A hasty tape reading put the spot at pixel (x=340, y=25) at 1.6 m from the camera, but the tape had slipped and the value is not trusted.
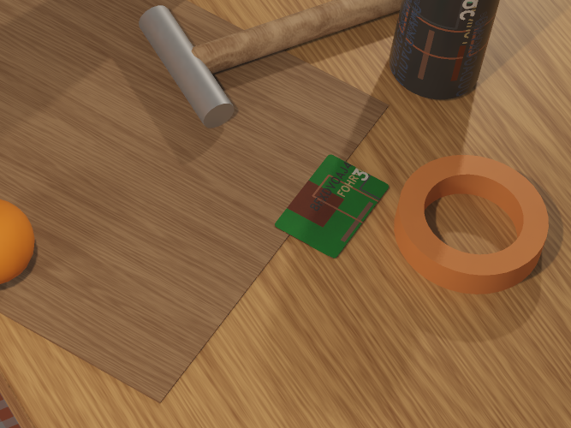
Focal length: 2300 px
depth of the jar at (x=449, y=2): 1.7 m
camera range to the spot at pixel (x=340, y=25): 1.8 m
